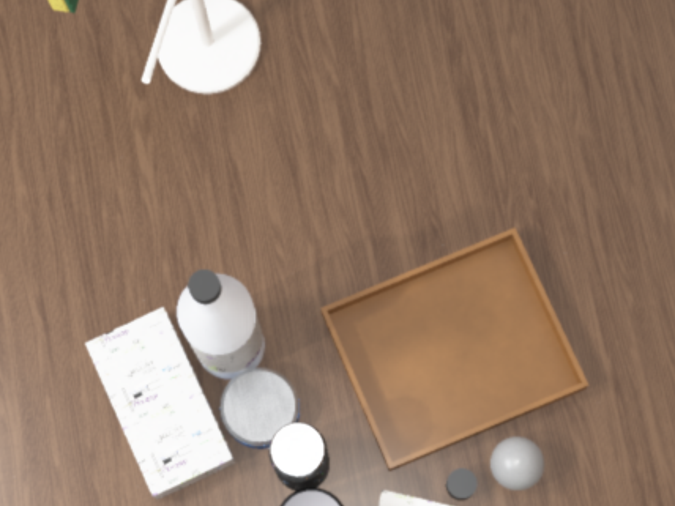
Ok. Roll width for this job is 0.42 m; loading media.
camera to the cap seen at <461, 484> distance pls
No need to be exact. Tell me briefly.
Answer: The camera sees the cap seen at <461, 484> at a depth of 1.7 m.
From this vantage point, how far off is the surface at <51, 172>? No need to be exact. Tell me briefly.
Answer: The surface at <51, 172> is at a depth of 1.8 m.
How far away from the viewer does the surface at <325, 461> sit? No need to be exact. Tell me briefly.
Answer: In camera coordinates, the surface at <325, 461> has a depth of 1.6 m.
